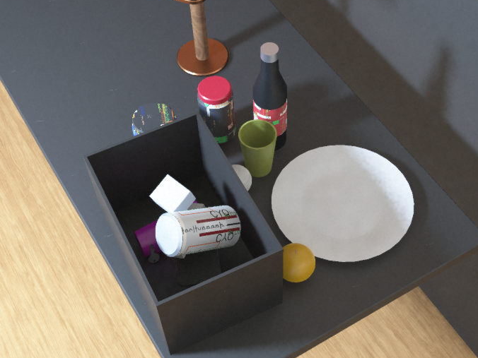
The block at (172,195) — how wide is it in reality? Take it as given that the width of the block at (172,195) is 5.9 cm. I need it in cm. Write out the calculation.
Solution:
True size ≈ 5.9 cm (from the question)
Answer: 5.9 cm
